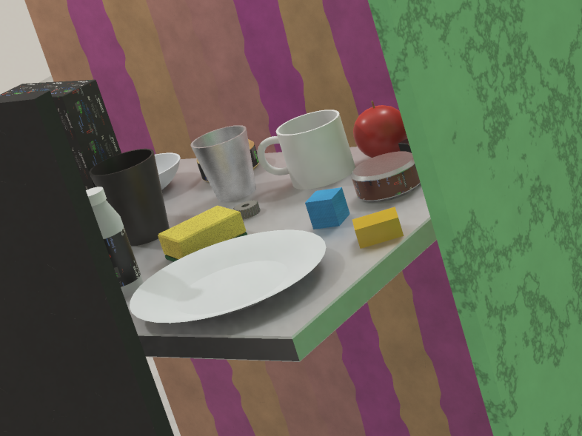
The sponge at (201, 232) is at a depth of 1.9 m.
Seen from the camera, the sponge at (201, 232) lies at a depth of 1.9 m.
